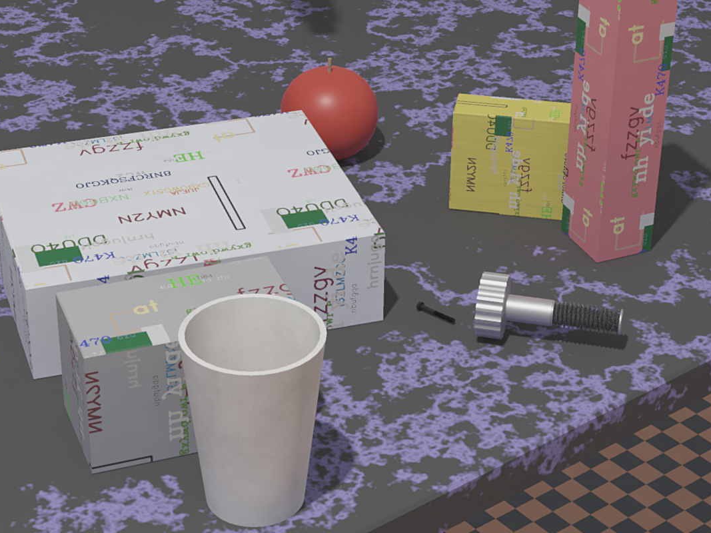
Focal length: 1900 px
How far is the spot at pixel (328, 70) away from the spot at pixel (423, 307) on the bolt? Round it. 9 inches
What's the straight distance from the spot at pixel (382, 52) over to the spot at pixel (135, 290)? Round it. 20 inches
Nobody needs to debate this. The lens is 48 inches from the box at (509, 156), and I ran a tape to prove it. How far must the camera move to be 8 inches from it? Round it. 40 inches
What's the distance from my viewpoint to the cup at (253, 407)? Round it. 36 inches
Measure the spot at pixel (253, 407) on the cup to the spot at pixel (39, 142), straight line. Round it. 18 inches
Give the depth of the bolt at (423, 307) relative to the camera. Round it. 45 inches
